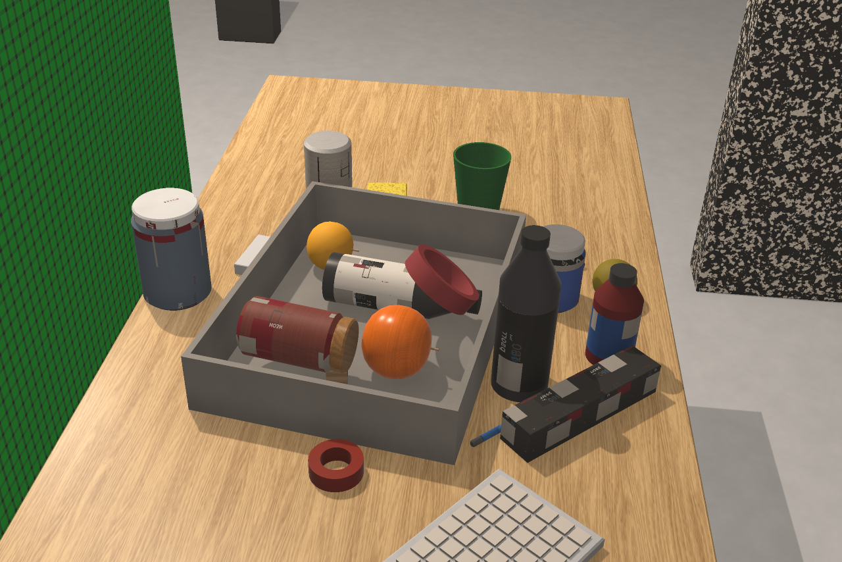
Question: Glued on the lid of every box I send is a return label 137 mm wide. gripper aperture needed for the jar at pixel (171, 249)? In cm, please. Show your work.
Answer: Depth ≈ 118.0 cm
Endpoints: (136, 254), (205, 244)
Size in pixels = √((205 − 136)² + (254 − 244)²) = 70 px
Focal length ≈ 970 px
Physical size = depth × size in pixels / focal length = 118.0 × 70 / 970 = 8.5 cm
